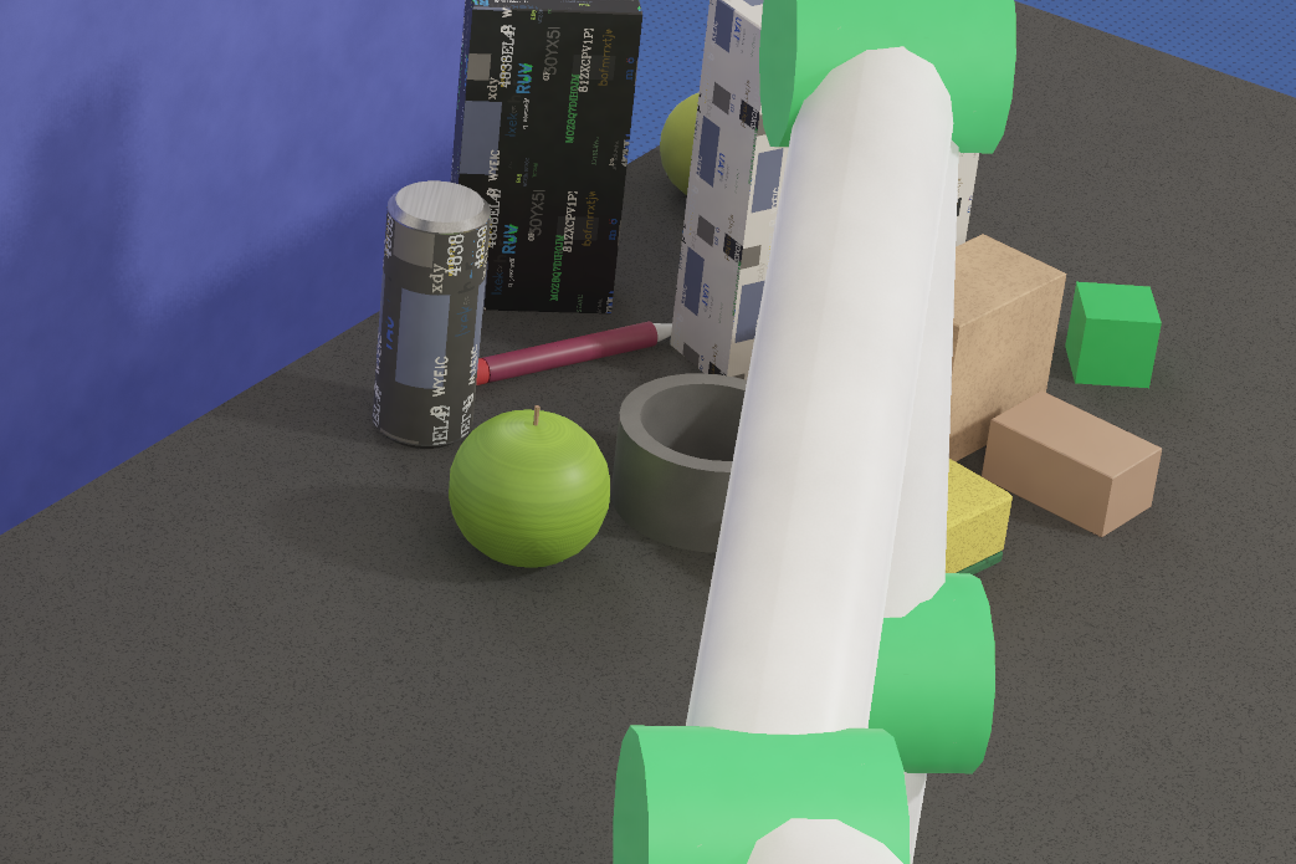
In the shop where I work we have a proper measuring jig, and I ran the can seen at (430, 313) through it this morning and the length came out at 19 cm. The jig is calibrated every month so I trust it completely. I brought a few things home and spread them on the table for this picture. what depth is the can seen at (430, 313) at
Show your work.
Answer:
Real span = 19.0 cm (your figure)
Endpoints: (422, 448), (441, 181)
Span in the image = sqrt((441 - 422)^2 + (448 - 181)^2) = 268 px
Focal length ≈ 3810 px
Depth = focal length * real span / span in the image = 3810 * 19.0 / 268 = 270.1 cm
